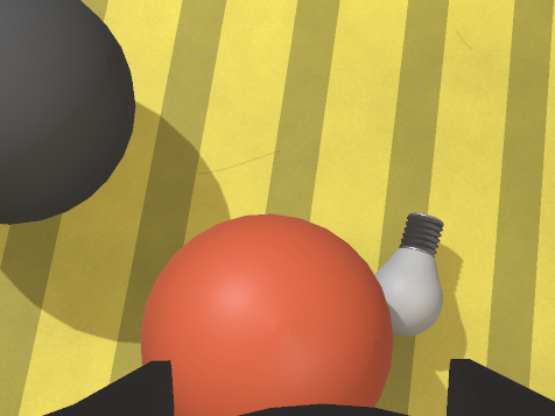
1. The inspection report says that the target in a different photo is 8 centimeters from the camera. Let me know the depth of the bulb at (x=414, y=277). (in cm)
22 centimeters
